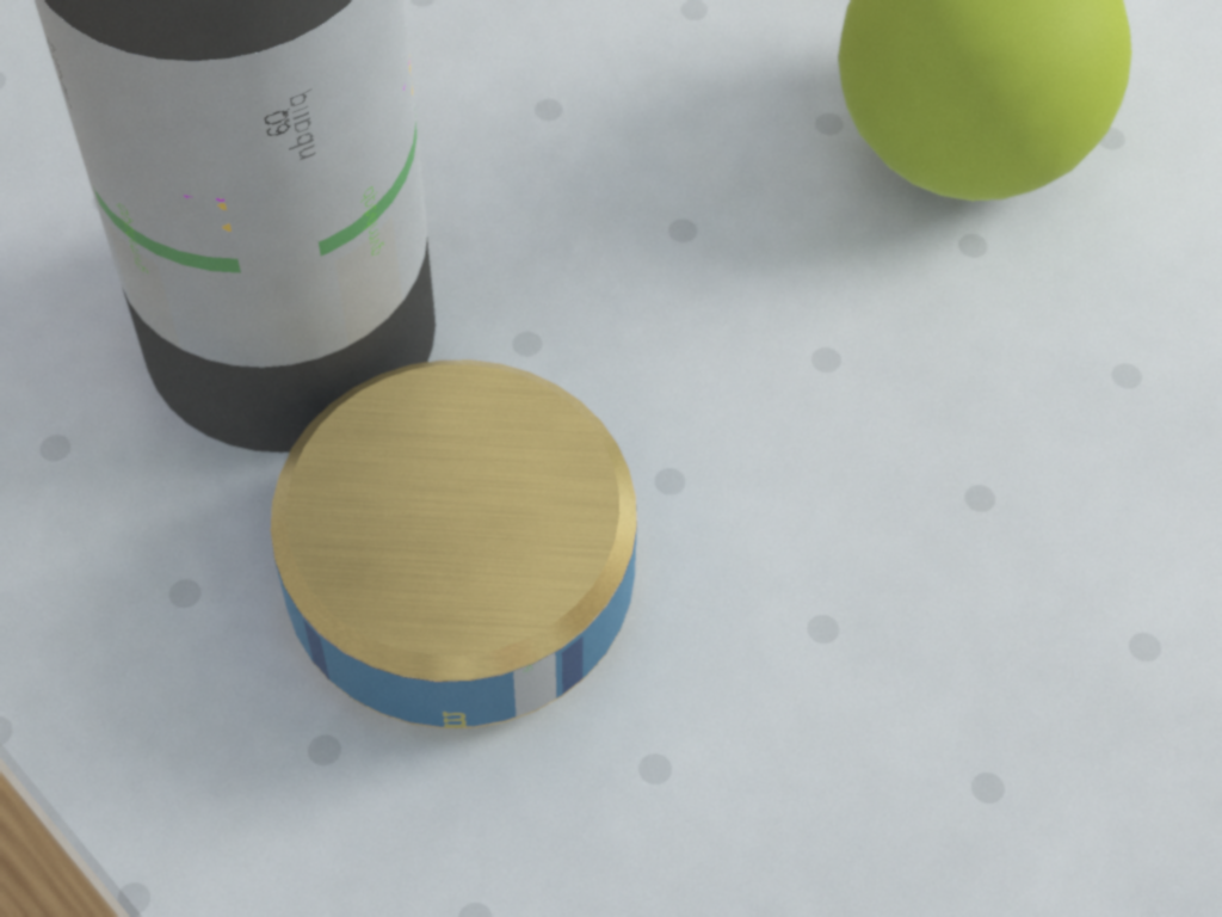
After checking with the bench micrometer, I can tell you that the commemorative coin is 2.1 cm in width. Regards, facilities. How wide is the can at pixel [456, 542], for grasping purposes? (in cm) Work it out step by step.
Distance ≈ 52.9 cm
Edge pixels: (272, 543), (635, 543)
Apparent span = 635 − 272 = 363 px
Focal length ≈ 2300 px
Real span = distance × apparent span ÷ focal length = 52.9 × 363 ÷ 2300 = 8.3 cm
